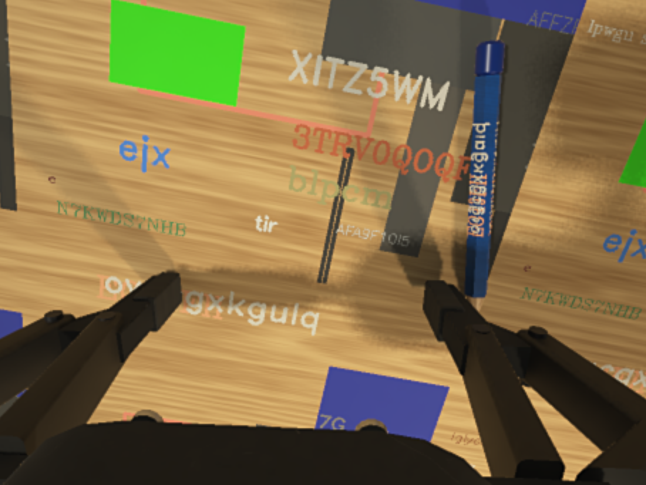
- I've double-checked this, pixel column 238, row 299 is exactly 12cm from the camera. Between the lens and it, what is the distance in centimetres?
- 12cm
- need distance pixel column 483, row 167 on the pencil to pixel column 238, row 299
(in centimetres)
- 7.7cm
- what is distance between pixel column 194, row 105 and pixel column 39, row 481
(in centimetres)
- 8.8cm
